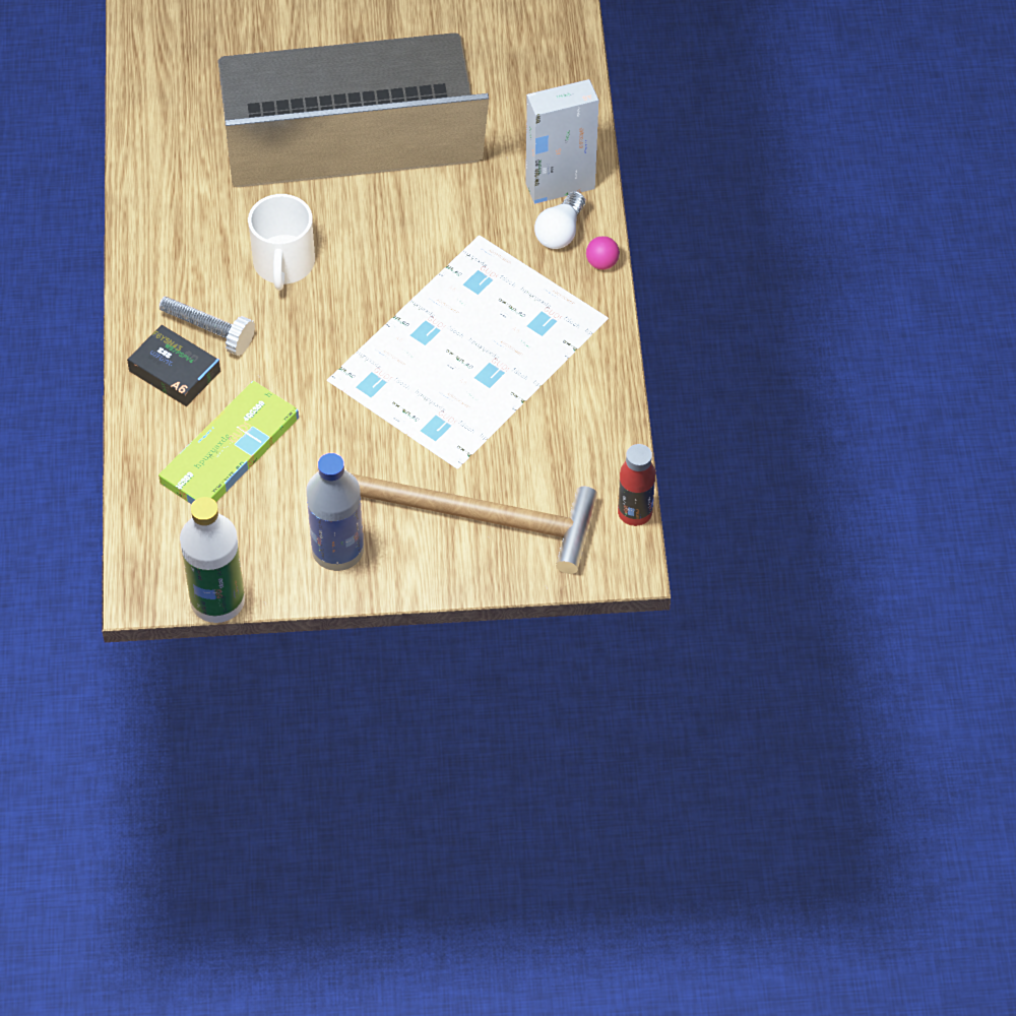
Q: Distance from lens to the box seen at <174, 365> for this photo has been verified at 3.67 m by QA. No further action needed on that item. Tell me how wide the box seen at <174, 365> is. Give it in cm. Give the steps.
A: Distance = 367.0 cm (your figure)
Edges: (141, 345), (206, 385)
Size in the image = √((206 − 141)² + (385 − 345)²) = 76 px
Focal length ≈ 2970 px
Physical size = distance × size in the image ÷ focal length = 367.0 × 76 ÷ 2970 = 9.4 cm
